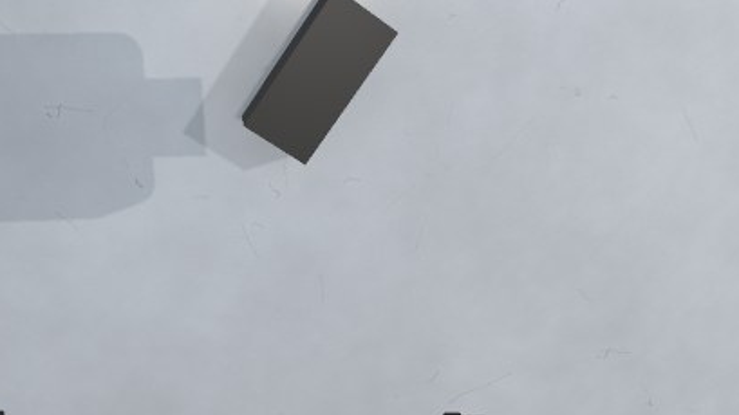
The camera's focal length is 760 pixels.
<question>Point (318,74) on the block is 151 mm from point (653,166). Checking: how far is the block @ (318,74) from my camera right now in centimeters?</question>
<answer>about 27.1 cm</answer>
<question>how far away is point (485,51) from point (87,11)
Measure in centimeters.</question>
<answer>about 14.7 cm</answer>
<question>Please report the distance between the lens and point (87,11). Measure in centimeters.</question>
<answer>about 26.2 cm</answer>
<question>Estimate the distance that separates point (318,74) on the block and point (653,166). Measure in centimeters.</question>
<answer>15.1 cm</answer>
